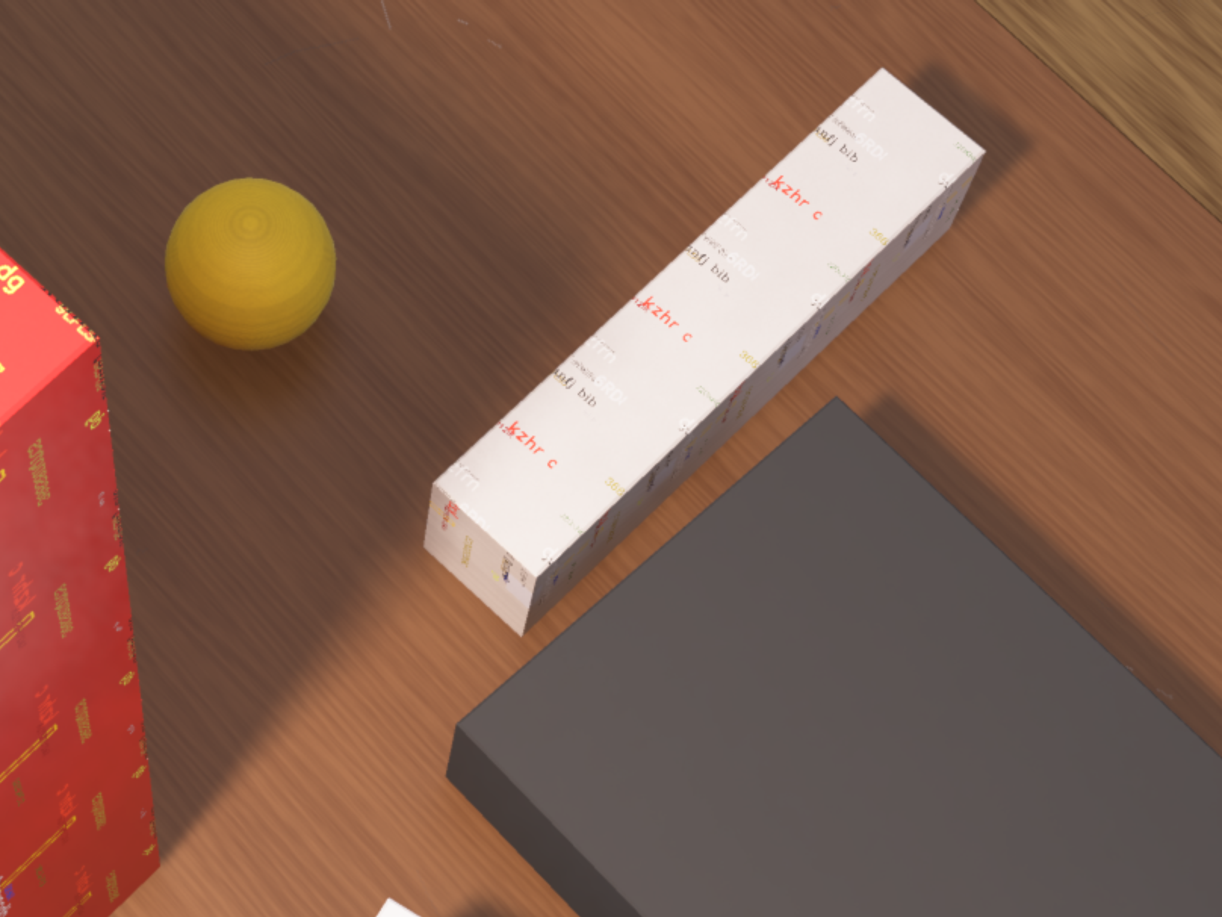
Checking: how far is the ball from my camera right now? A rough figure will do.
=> ~31 inches.
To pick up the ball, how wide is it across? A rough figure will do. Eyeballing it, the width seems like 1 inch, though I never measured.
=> ~2 inches.
